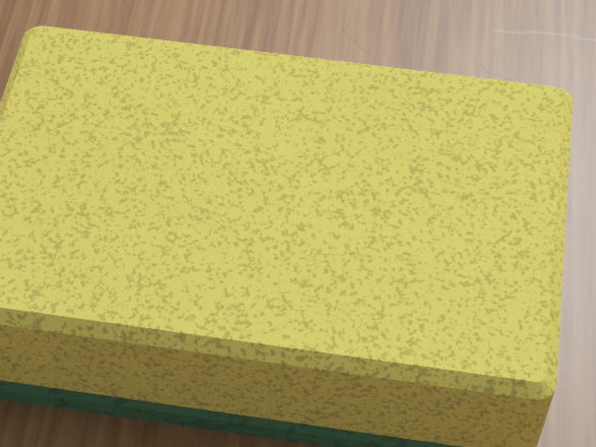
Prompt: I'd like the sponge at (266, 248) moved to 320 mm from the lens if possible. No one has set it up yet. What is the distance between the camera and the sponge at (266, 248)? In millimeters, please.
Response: 247 mm

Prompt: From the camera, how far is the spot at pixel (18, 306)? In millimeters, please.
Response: 239 mm

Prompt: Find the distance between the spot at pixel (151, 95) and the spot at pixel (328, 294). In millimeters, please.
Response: 53 mm

